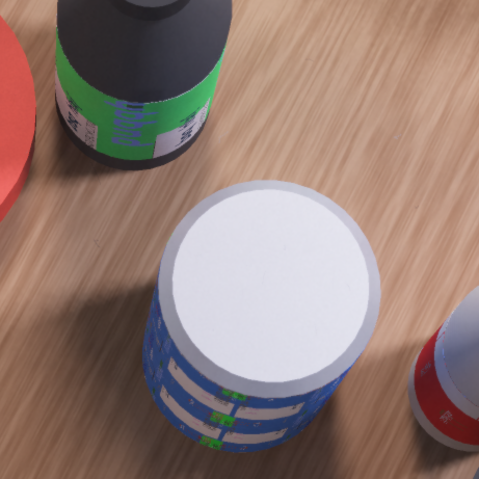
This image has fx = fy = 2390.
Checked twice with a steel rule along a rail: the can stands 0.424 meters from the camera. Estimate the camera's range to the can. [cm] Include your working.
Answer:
Distance from the camera = 42.4 cm (given)
There's nothing to calculate: the depth is 42.4 cm.
